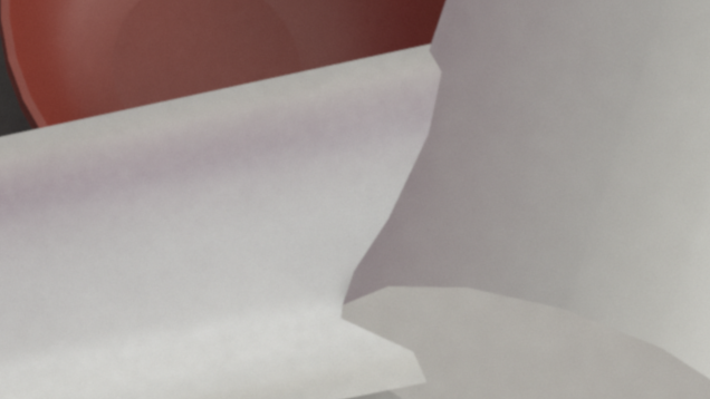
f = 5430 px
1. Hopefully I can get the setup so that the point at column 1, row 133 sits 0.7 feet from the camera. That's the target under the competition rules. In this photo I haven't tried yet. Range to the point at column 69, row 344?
Approximately 4.4 feet
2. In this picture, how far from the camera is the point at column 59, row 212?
Approximately 4.4 feet
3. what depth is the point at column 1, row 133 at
Approximately 6.3 feet
